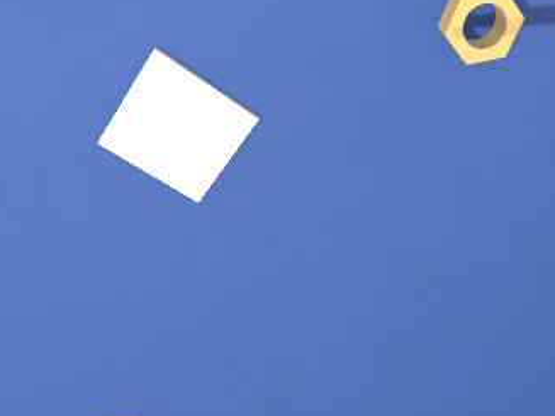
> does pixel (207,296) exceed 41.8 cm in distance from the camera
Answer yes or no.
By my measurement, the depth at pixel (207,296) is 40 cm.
No
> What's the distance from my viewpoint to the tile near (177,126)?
33.9 cm
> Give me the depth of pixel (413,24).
31.3 cm
